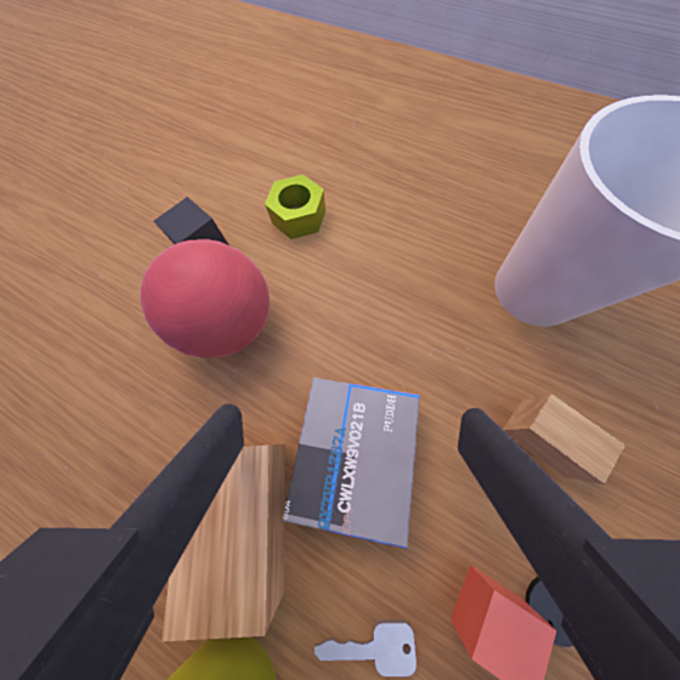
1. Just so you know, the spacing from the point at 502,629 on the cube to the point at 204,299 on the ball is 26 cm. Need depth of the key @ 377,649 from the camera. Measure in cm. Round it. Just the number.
18
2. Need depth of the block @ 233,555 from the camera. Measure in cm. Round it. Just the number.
16
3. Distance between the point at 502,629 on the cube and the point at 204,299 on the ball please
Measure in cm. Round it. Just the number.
26
